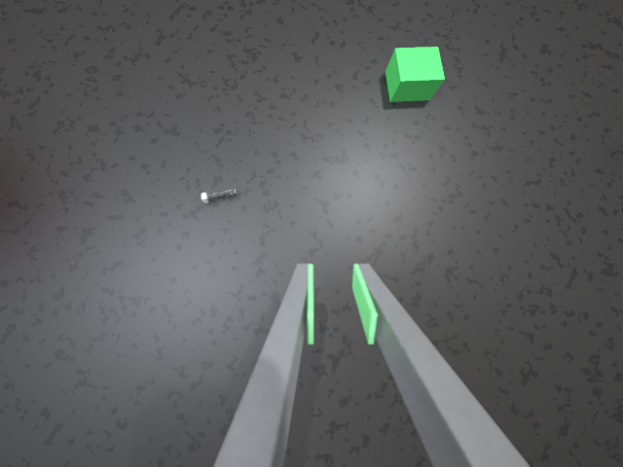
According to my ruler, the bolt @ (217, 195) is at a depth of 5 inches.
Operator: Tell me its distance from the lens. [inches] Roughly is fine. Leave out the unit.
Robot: 5
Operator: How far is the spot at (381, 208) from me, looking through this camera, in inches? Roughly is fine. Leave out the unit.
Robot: 5
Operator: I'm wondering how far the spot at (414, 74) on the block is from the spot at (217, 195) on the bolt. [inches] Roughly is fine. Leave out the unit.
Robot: 5
